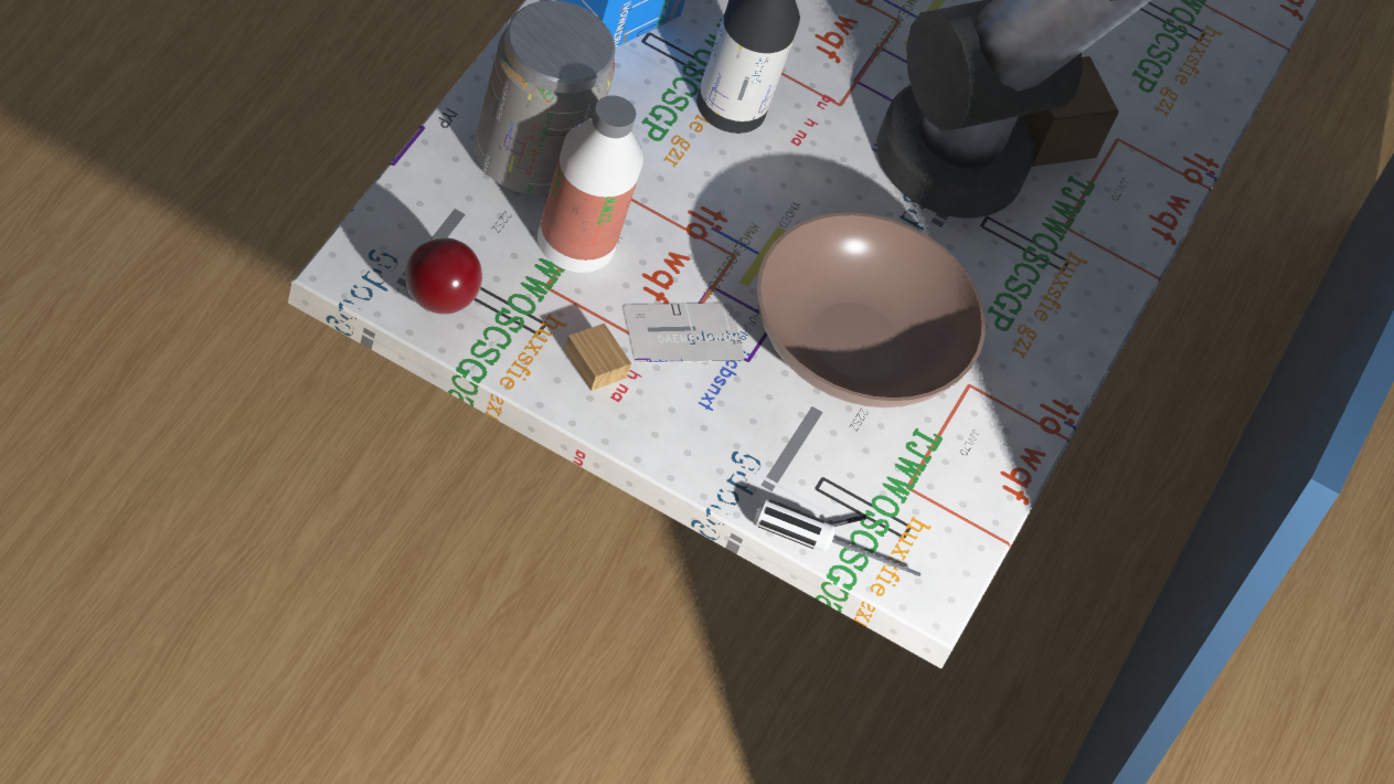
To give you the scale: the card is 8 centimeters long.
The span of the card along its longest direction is 8 centimeters.
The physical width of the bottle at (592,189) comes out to 6 centimeters.
